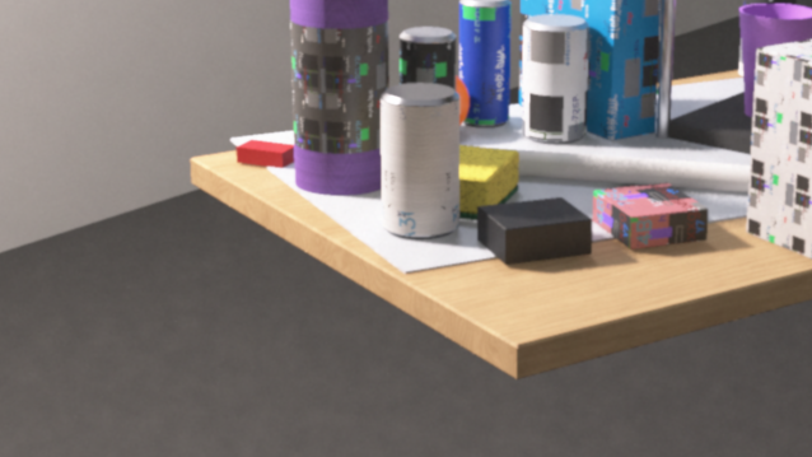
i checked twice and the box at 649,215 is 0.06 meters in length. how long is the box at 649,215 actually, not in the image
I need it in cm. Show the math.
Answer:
Actual size = 6.0 cm, as given
So the length is 6.0 cm.
